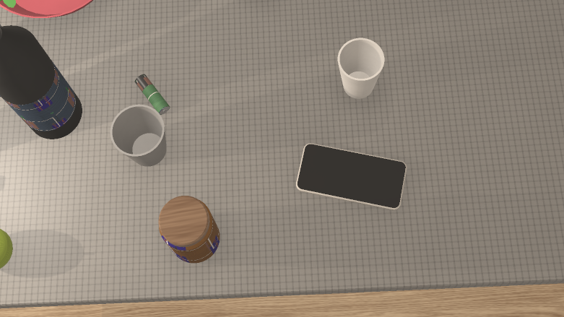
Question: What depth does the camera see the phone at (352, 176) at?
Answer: Close to 1316 millimeters.

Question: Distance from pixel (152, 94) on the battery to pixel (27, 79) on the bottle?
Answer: Roughly 247 millimeters.

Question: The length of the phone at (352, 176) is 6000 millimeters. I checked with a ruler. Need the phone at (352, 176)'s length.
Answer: Roughly 158 millimeters. The 6000 millimeters figure must have the wrong number or unit.

